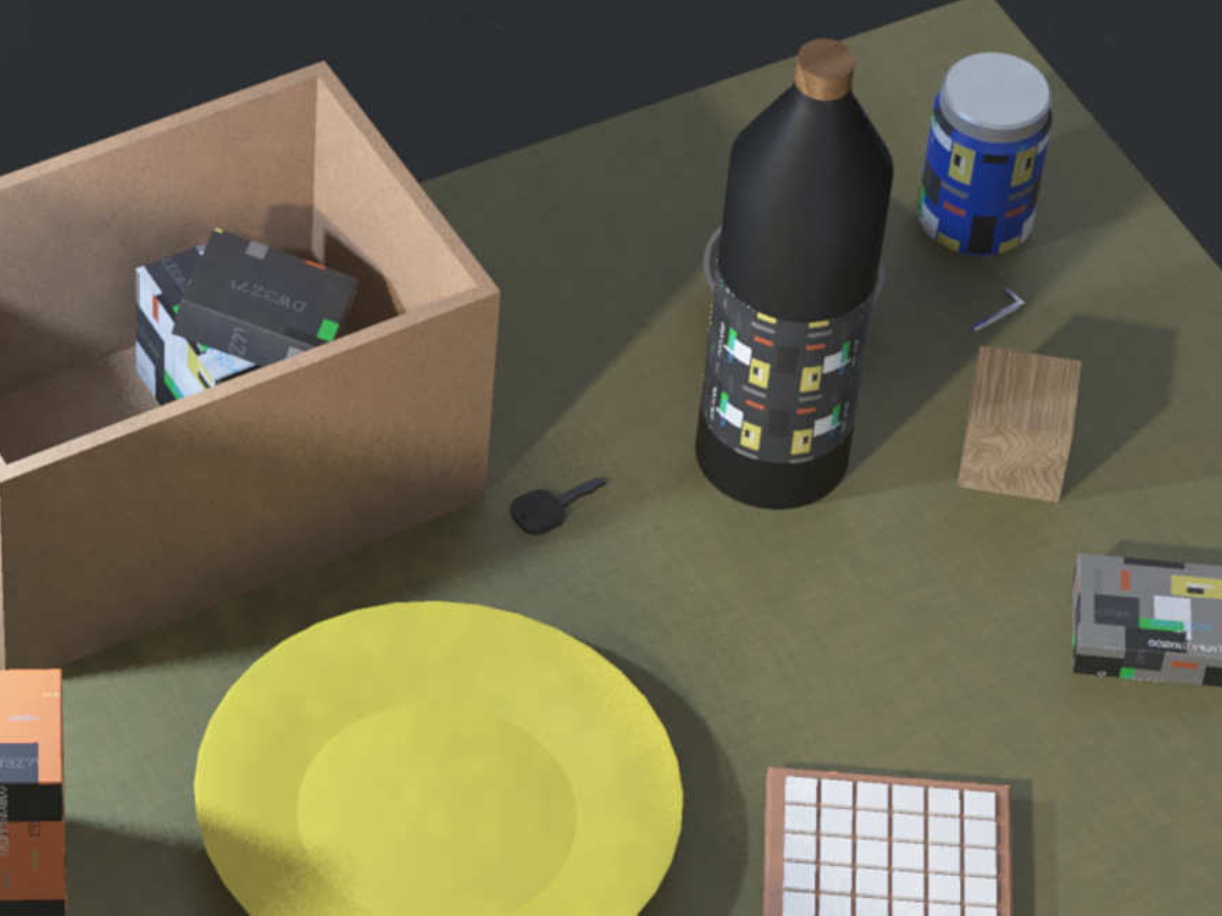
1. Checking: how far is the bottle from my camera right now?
2.64 m.
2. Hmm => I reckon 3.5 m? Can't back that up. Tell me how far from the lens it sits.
2.64 m.
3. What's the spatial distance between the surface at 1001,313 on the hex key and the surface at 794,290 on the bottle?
0.27 m.
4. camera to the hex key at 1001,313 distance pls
2.87 m.
